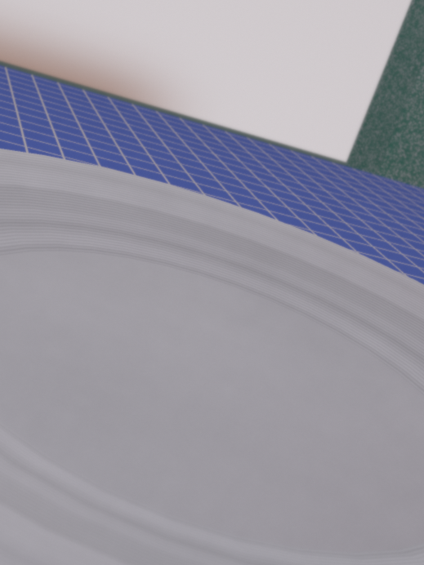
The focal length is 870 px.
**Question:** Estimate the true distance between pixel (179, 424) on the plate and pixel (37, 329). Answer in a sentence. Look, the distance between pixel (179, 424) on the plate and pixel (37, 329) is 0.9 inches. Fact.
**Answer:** The 3D distance between pixel (179, 424) on the plate and pixel (37, 329) comes to 0.9 inches.

